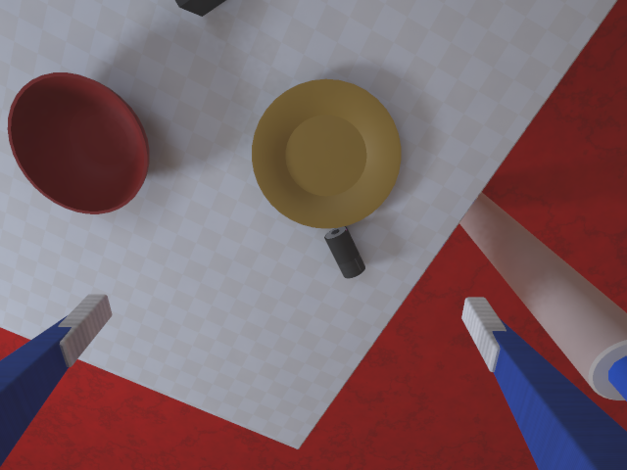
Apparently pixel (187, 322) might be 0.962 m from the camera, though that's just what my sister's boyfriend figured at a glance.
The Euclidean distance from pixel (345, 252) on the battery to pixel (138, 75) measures 0.262 m.
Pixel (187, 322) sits 0.481 m from the camera.
